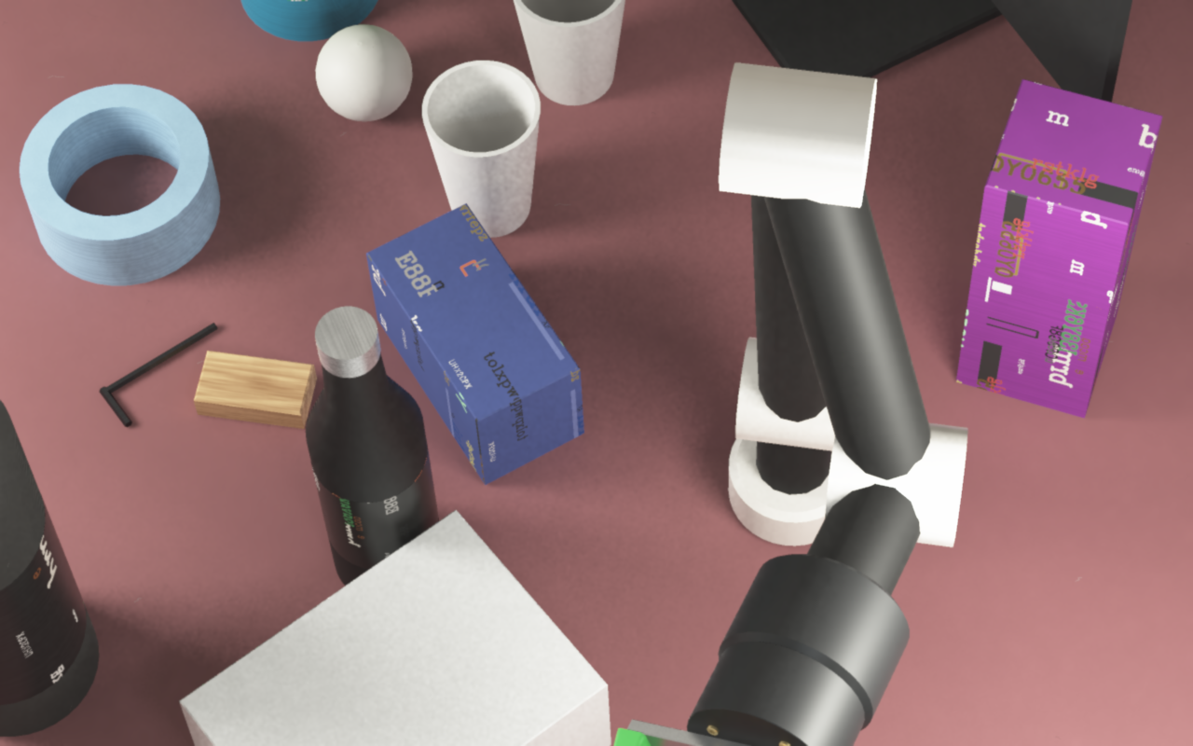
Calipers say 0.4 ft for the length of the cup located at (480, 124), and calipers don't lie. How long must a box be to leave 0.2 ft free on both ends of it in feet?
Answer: 0.8
